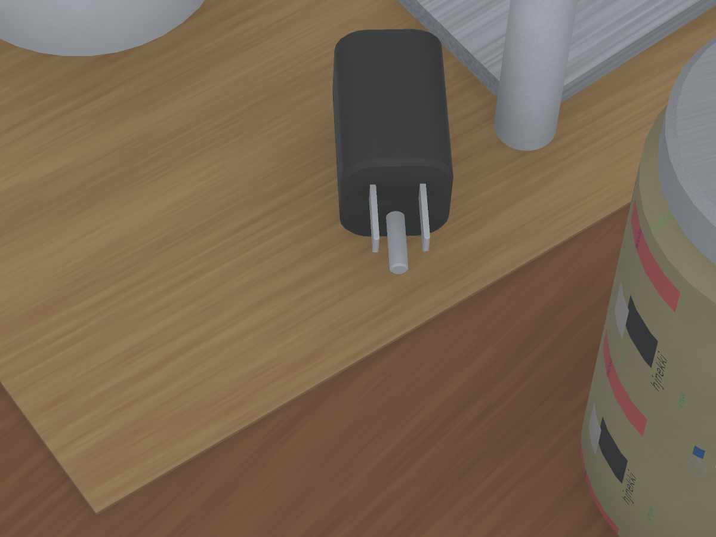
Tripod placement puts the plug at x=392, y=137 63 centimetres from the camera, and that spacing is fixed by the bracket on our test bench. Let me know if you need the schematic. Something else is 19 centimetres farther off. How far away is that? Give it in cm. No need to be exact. 82
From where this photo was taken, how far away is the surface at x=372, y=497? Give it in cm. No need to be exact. 61
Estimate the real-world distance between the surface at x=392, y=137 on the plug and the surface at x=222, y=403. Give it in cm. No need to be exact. 8
